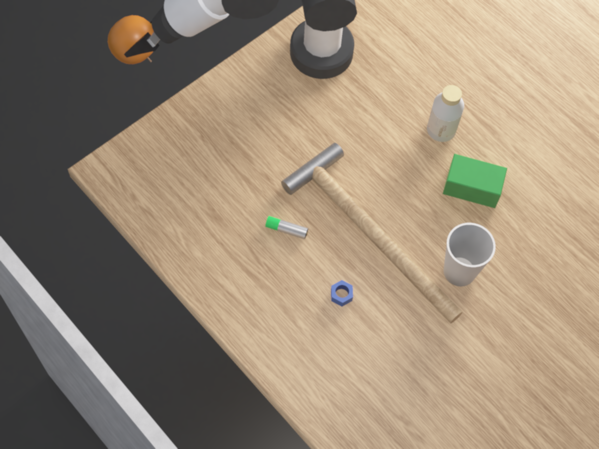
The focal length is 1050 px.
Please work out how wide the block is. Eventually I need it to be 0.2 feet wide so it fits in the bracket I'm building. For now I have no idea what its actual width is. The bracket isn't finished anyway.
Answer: 0.3 feet
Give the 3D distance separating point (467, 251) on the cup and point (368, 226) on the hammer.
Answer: 0.5 feet
